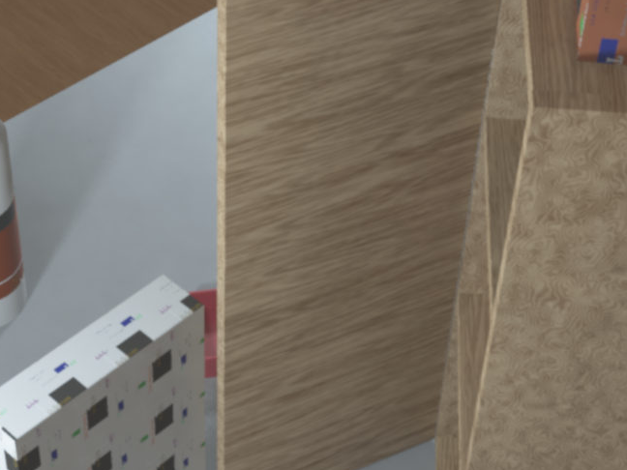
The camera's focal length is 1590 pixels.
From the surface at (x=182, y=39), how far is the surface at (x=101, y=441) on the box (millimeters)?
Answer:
I'd say 849 millimetres.
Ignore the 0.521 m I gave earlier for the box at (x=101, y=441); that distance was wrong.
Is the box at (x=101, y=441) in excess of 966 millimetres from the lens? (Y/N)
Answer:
Y
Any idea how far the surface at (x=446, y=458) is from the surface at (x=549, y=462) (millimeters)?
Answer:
Straight line: 348 millimetres.
